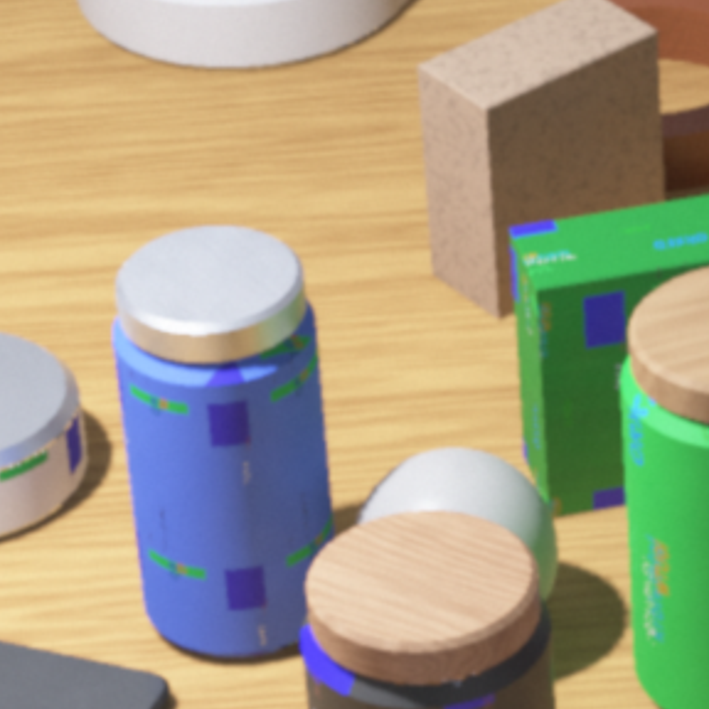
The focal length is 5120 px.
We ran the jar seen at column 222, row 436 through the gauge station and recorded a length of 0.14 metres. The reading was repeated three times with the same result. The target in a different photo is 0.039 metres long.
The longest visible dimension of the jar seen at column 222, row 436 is 0.14 metres.
